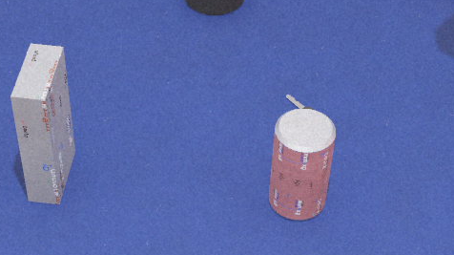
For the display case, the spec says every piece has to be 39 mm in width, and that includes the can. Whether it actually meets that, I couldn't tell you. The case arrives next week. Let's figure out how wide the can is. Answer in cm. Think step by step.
Distance from the camera ≈ 112.8 cm
Endpoints: (272, 161), (330, 167)
Size in pixels = √((330 − 272)² + (167 − 161)²) = 58 px
Focal length ≈ 1030 px
Actual size = distance from the camera × size in pixels ÷ focal length = 112.8 × 58 ÷ 1030 = 6.4 cm
